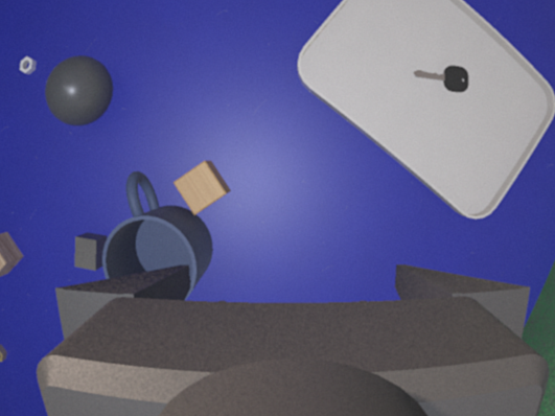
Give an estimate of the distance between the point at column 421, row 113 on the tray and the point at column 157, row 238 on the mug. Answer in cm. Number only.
28.3
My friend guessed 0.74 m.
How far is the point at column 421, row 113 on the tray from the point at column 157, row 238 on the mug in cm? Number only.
28.3
